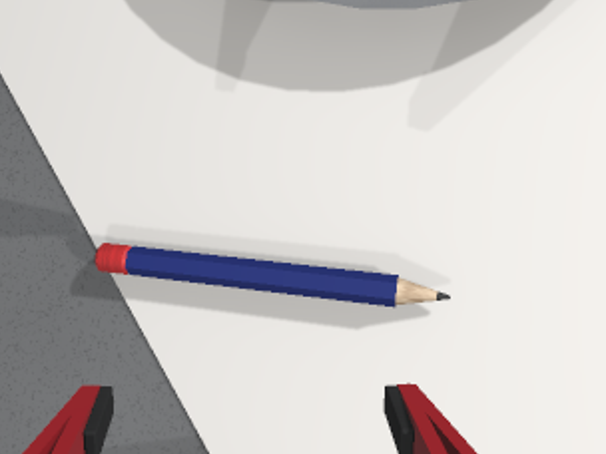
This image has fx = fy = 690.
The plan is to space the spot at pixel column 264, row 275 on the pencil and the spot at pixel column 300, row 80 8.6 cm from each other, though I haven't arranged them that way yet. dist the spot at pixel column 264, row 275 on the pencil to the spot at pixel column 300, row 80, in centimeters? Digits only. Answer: 6.4
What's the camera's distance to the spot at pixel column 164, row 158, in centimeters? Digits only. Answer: 22.6
